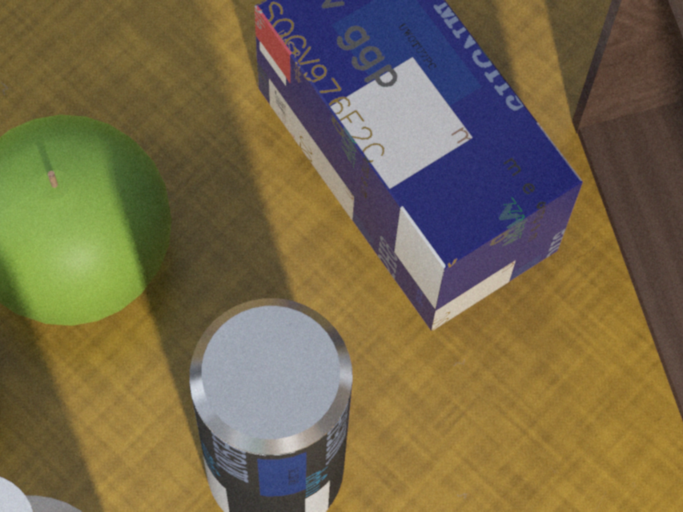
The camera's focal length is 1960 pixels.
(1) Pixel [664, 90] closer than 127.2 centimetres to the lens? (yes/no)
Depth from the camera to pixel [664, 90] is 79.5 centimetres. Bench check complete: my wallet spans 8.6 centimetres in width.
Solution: yes
